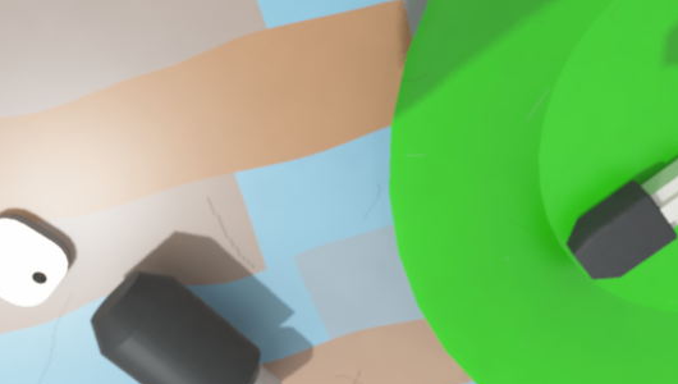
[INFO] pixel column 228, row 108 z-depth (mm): 173
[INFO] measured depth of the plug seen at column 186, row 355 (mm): 172
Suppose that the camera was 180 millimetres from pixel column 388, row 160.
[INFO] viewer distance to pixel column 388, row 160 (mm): 180
